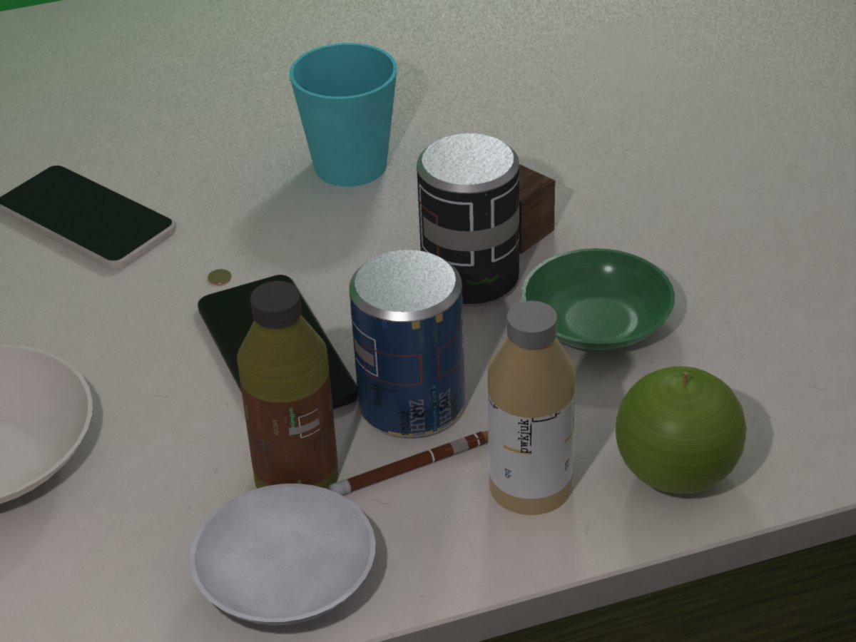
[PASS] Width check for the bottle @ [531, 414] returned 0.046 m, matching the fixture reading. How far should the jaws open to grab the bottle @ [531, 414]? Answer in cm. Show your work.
Actual size = 4.6 cm, as given
Answer: 4.6 cm
